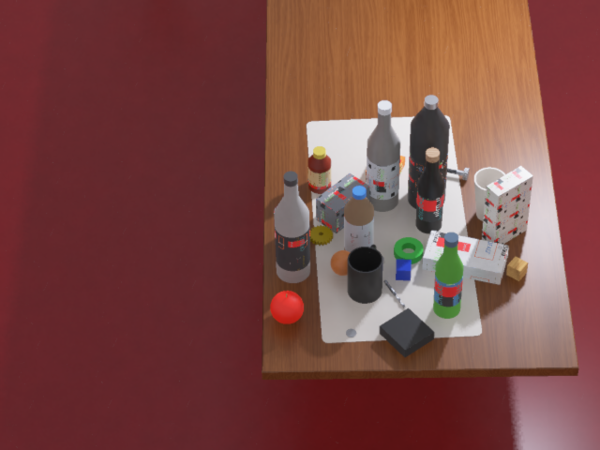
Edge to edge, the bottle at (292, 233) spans 7 centimetres.
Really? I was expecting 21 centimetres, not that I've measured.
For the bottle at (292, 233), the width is 7 centimetres.
